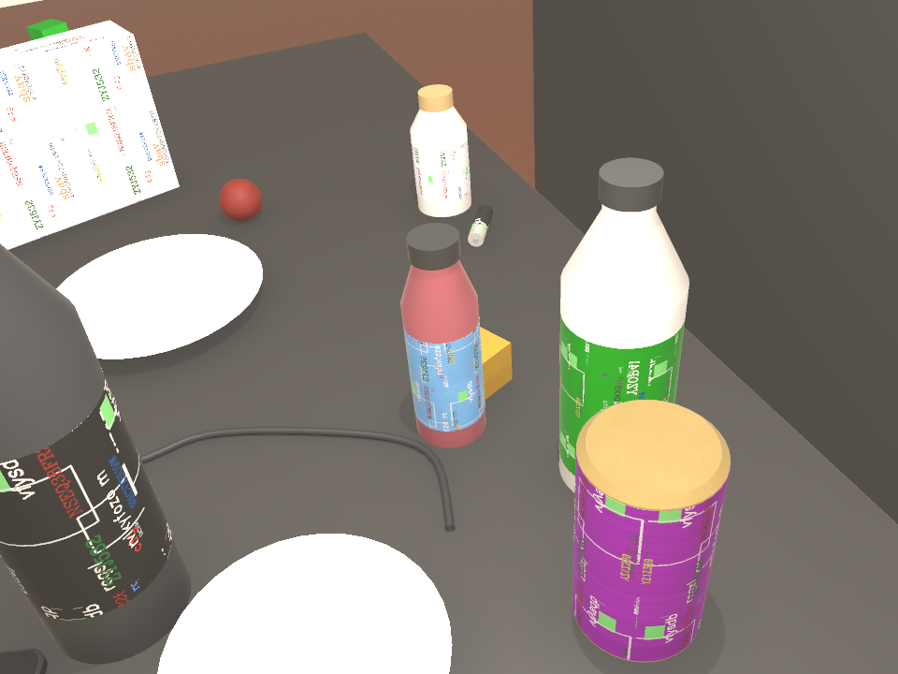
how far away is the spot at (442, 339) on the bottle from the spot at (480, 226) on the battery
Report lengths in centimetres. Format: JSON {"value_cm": 26.5}
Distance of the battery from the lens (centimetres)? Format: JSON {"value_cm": 73.3}
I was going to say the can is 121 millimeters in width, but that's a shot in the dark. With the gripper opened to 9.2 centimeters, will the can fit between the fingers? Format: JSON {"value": true}
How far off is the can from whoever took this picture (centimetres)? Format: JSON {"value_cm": 35.1}
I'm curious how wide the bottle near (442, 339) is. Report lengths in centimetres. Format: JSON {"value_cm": 4.5}
